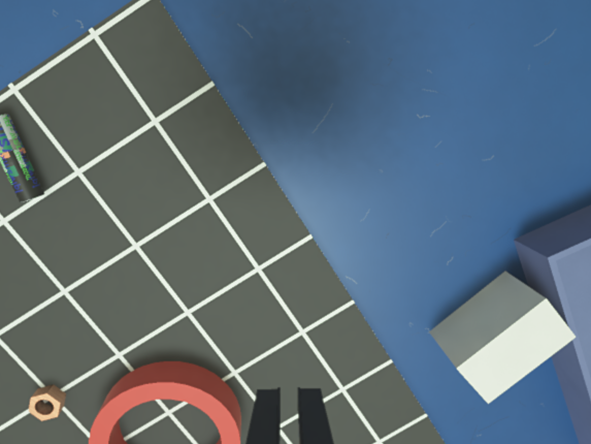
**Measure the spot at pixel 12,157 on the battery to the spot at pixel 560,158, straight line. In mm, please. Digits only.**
346

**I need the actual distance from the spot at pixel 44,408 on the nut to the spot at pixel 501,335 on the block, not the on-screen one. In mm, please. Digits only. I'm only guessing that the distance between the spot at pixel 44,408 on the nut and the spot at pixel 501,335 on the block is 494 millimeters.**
312

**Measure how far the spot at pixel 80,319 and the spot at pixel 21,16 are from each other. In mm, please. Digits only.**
190

